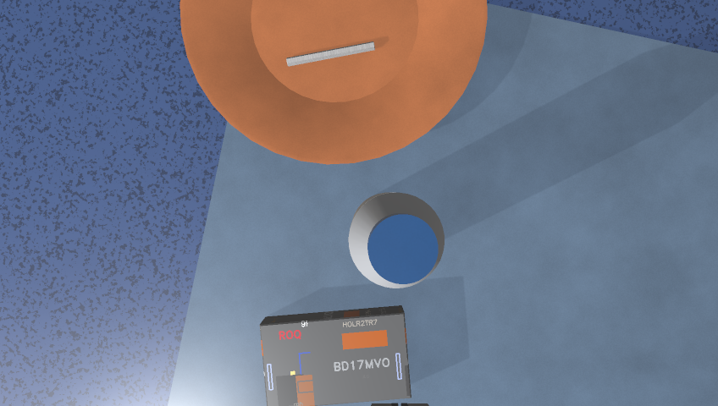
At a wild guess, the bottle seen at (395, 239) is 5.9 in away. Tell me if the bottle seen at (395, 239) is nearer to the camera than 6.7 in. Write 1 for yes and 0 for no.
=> 0
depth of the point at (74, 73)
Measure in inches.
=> ~12.9 in
